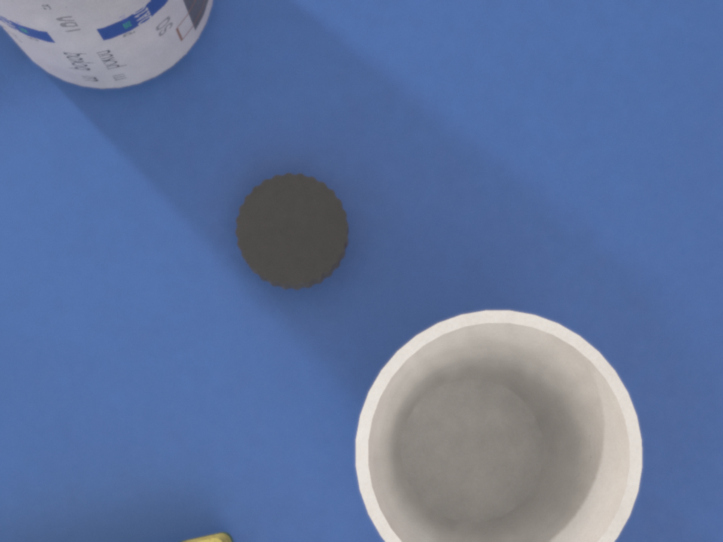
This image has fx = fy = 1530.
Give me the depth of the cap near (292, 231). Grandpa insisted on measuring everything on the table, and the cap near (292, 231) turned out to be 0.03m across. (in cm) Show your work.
True size ~ 3.0 cm, as given
Edge pixels: (235, 231), (348, 231)
Apparent size = 348 - 235 = 113 px
Distance from the camera = focal length * true size / apparent size = 1530 * 3.0 / 113 = 40.6 cm
